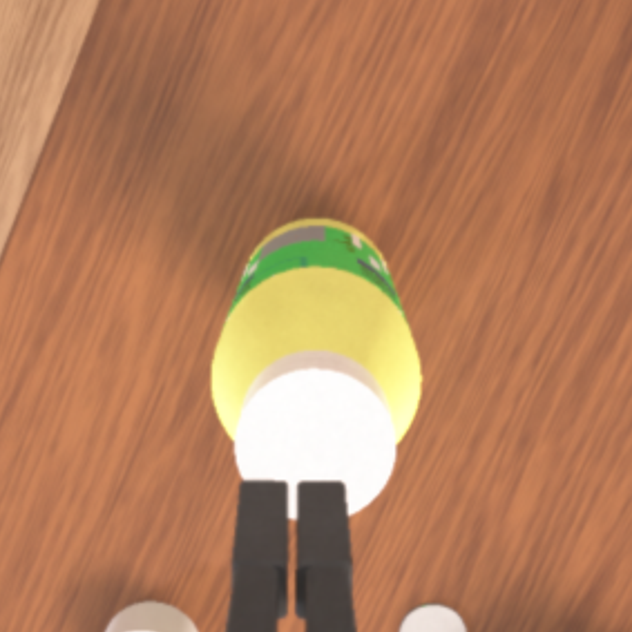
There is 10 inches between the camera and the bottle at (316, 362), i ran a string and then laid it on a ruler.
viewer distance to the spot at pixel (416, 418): 17 inches
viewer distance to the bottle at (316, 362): 10 inches
